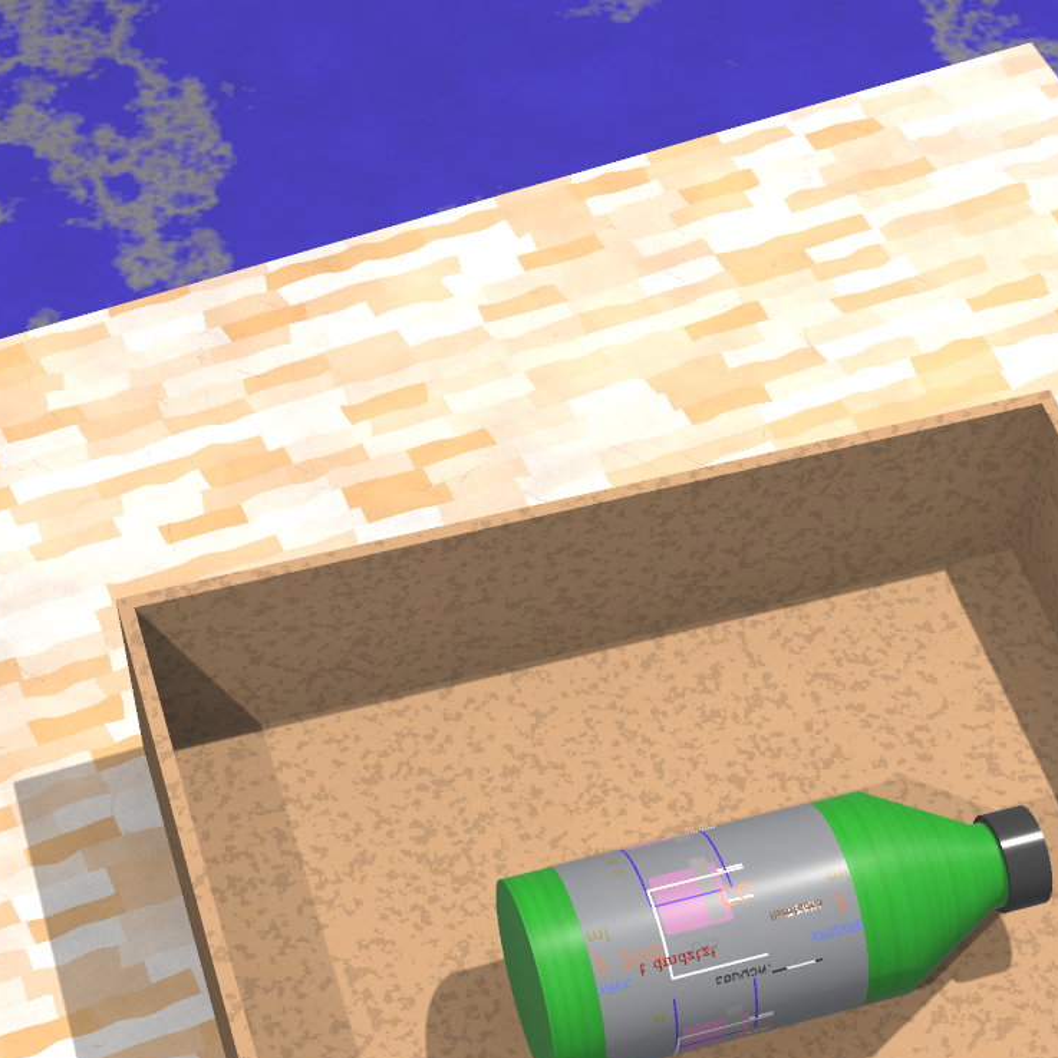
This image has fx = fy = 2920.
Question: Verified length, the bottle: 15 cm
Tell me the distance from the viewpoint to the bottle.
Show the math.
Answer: Real size = 15.0 cm (from the question)
Opposite edges: (512, 986), (1047, 850)
Apparent size = √((1047 - 512)² + (986 - 850)²) = 552 px
Distance from the camera = focal length · real size / apparent size = 2920 · 15.0 / 552 = 79.3 cm
